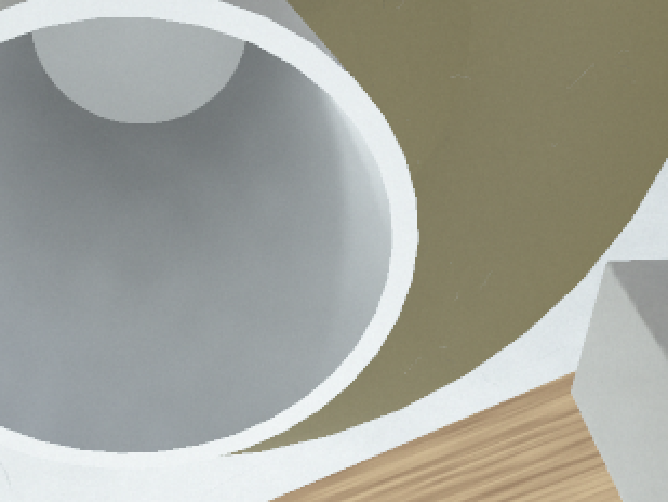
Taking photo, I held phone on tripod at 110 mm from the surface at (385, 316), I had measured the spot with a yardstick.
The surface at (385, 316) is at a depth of 110 mm.
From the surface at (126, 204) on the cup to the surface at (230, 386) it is 45 mm.
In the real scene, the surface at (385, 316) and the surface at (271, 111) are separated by 52 mm, point to point.
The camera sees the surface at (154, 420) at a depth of 120 mm.
